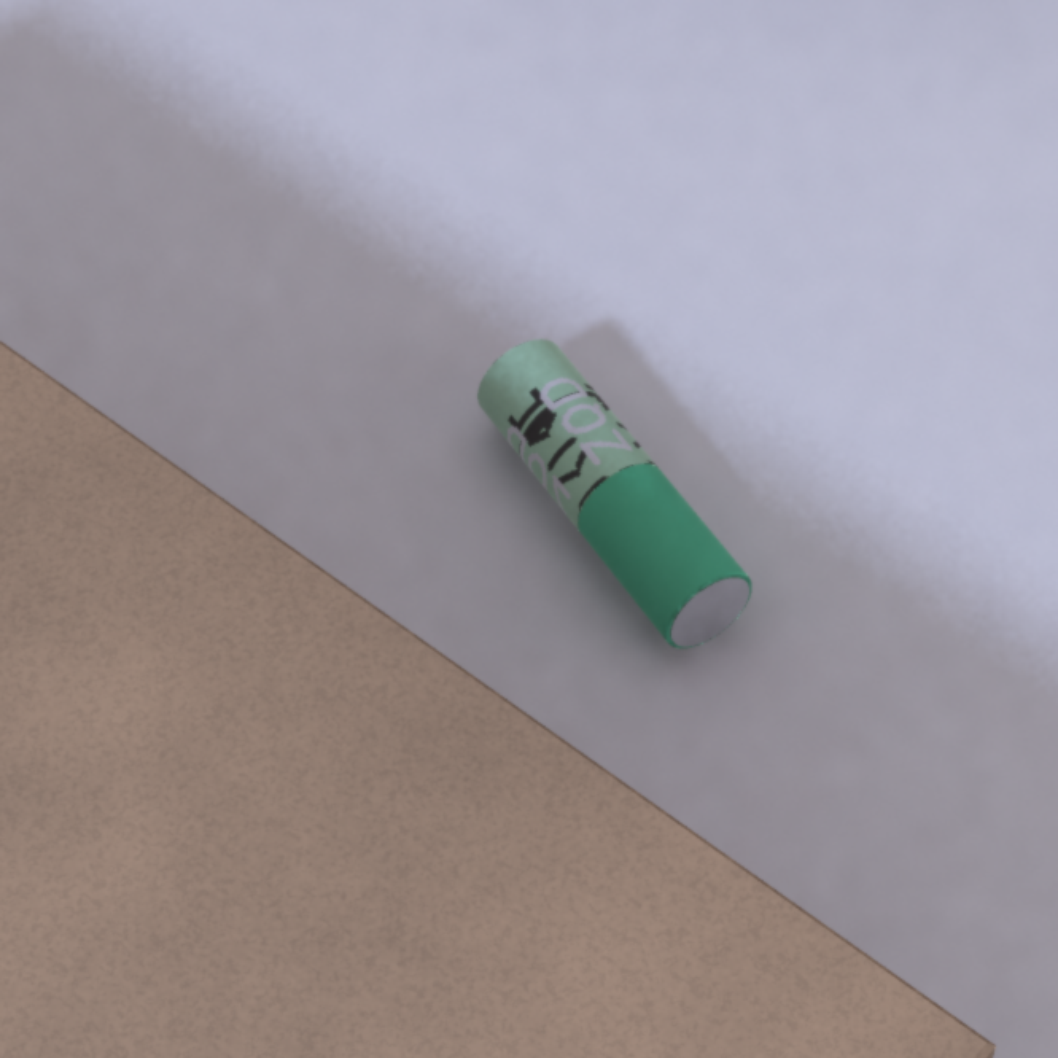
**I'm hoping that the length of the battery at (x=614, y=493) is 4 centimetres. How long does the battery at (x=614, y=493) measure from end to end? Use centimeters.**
5.1 cm.

